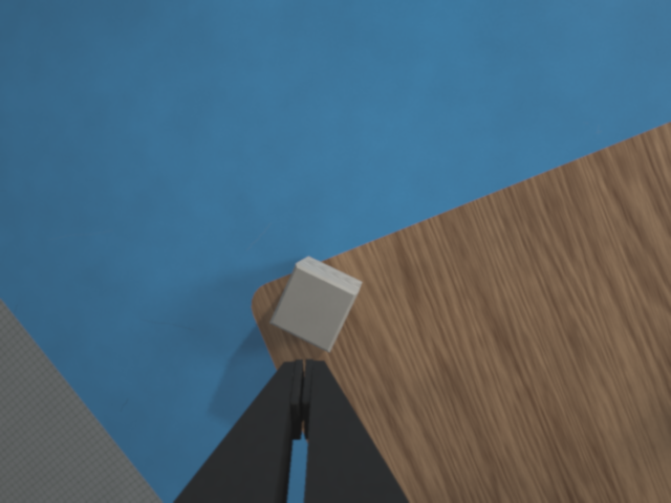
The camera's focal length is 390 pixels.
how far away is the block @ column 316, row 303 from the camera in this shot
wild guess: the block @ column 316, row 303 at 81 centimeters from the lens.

It's about 17 centimeters away.

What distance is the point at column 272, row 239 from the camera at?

The camera is 20 centimeters from the point at column 272, row 239.

